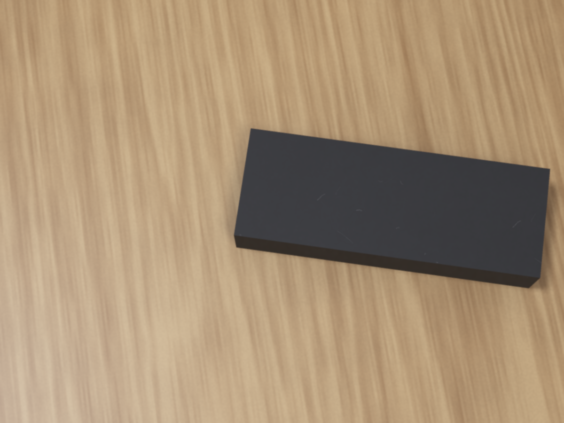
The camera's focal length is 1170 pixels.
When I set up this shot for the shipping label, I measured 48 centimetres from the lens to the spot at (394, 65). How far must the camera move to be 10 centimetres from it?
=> 38 centimetres
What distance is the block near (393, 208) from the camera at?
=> ~44 centimetres
